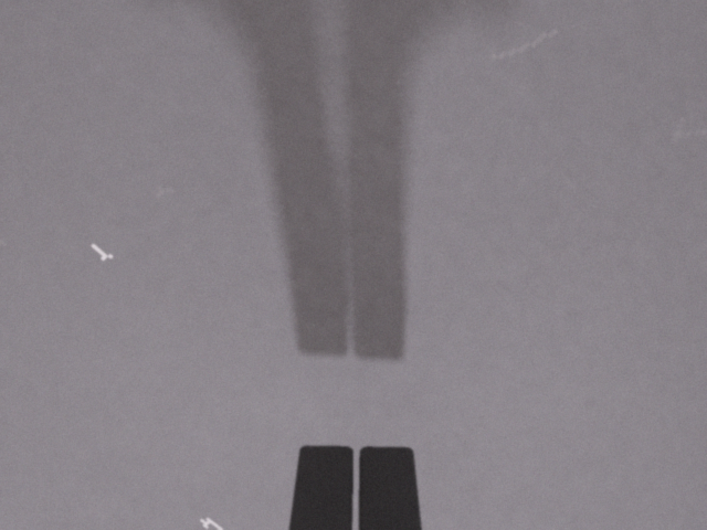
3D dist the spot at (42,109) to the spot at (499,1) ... 73 mm
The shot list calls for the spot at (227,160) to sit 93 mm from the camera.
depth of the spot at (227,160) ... 98 mm
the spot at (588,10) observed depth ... 87 mm
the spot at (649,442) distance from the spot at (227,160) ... 95 mm
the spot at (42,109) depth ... 96 mm
